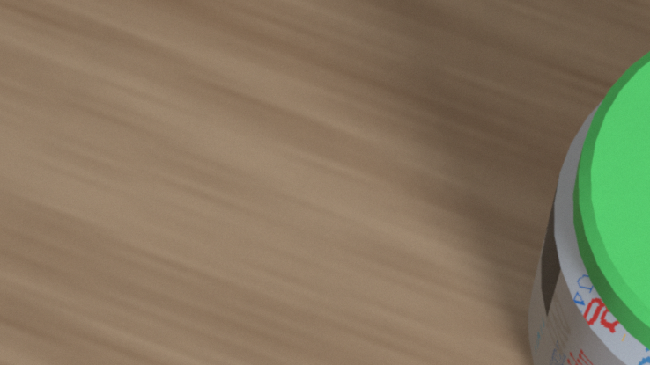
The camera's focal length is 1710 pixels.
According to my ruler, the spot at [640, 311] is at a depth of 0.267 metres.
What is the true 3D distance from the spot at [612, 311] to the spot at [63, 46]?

0.161 metres.

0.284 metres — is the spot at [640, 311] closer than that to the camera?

Yep.

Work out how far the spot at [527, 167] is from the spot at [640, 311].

0.108 metres.

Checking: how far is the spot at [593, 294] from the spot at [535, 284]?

0.054 metres.

